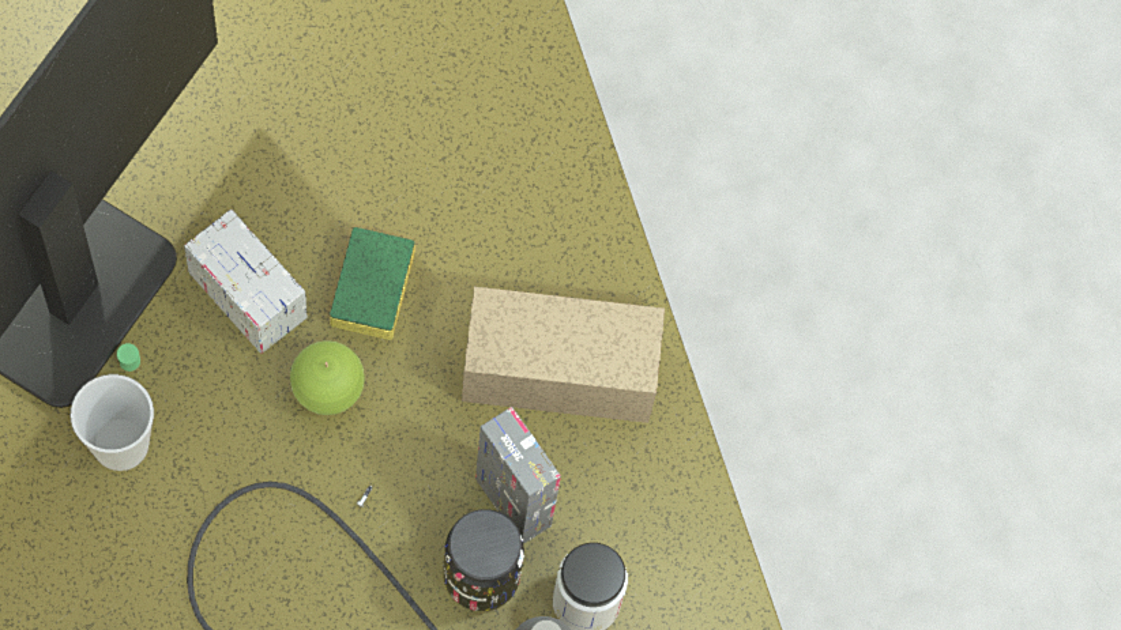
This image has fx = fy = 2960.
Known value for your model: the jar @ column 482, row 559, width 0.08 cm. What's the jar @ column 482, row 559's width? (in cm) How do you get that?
0.08 cm can't be right, so I'll go by the picture.
Distance from the camera ≈ 292.6 cm
Edge pixels: (444, 554), (520, 565)
Apparent span = √((520 - 444)² + (565 - 554)²) = 77 px
Real span = distance from the camera × apparent span / focal length = 292.6 × 77 / 2960 = 7.6 cm
